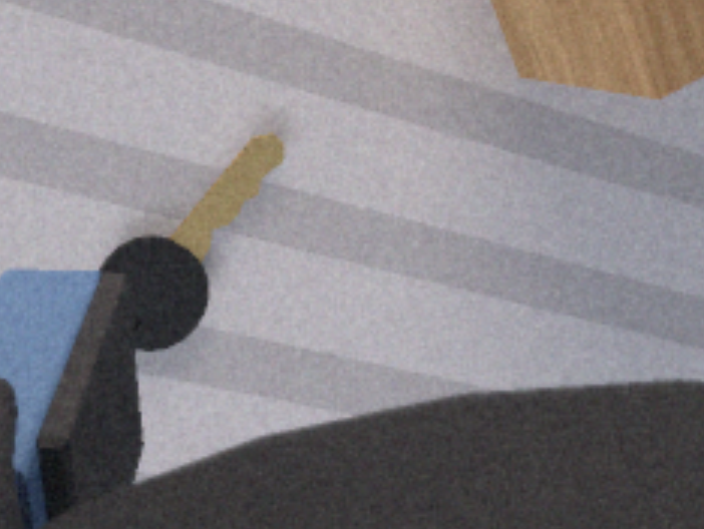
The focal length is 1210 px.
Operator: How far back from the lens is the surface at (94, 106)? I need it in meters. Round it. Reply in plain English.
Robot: It's roughly 0.22 m from the lens.
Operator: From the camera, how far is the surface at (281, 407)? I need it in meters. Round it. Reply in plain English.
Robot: I'd say 0.25 m.
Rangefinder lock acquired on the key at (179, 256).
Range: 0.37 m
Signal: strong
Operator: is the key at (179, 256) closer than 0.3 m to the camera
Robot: No
